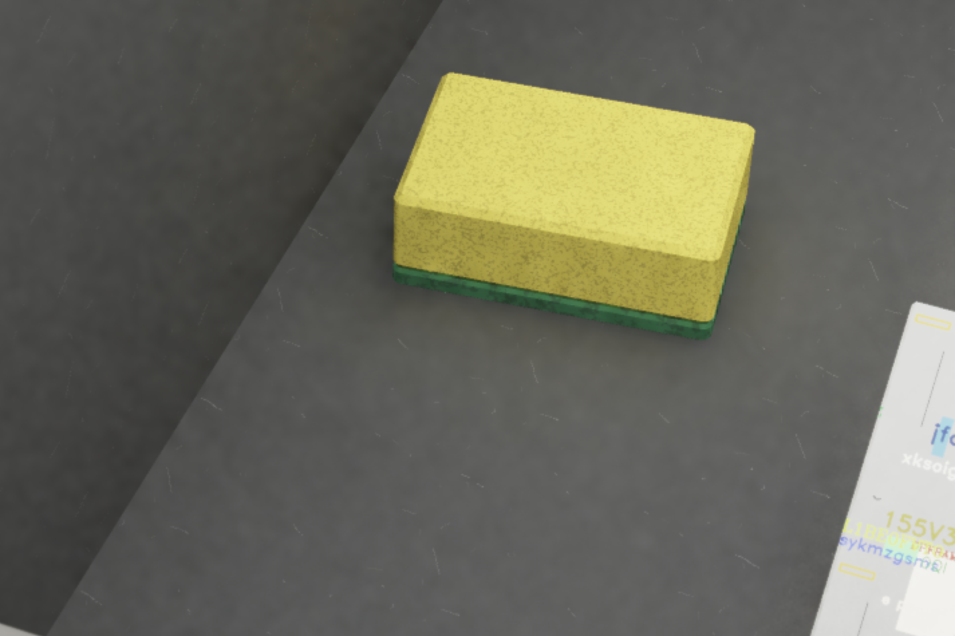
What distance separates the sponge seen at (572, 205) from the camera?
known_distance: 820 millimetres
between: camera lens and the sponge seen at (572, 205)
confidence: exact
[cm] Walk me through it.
Depth ≈ 82.0 cm (your figure)
Answer: 82.0 cm
